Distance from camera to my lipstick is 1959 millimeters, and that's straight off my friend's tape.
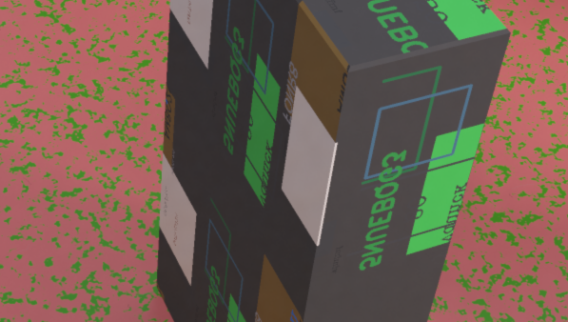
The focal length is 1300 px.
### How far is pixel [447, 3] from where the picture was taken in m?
approximately 0.28 metres

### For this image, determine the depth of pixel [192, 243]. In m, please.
approximately 0.389 metres

